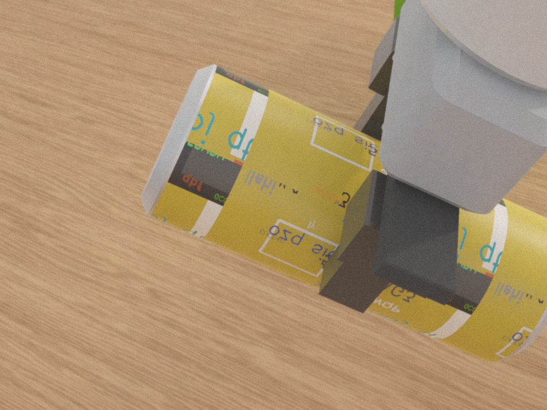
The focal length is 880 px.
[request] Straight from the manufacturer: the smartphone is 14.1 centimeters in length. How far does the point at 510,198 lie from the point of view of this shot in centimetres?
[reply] Approximately 204.9 centimeters.
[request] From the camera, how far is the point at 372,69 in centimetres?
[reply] Approximately 29.5 centimeters.
